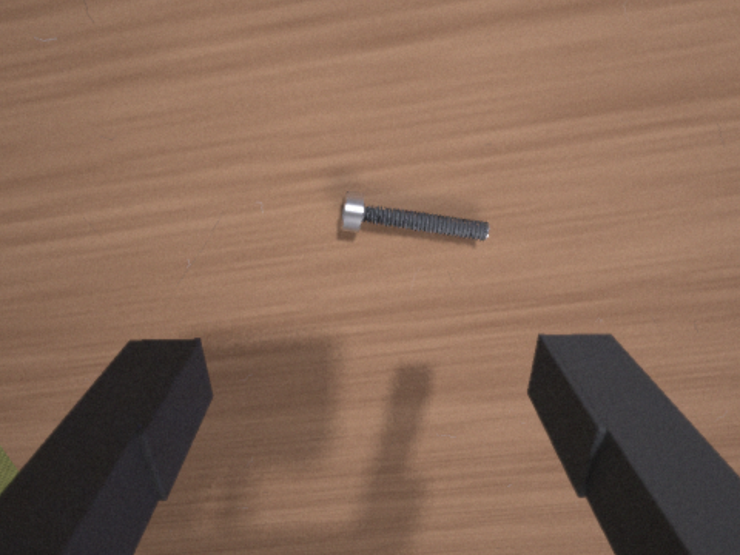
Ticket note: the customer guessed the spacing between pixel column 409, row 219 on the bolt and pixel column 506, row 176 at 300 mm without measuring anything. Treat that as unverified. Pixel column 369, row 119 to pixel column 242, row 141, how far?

48 mm.

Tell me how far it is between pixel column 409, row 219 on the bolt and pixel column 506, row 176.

41 mm.

